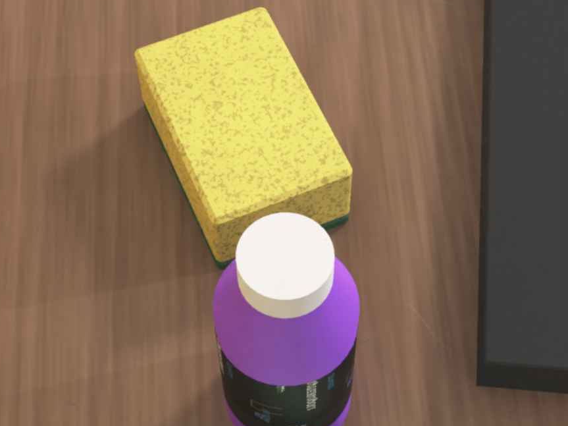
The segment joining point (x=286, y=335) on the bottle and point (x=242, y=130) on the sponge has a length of 12.4 centimetres.
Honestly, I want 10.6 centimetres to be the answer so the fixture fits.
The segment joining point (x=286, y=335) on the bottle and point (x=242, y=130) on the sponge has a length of 12.4 centimetres.
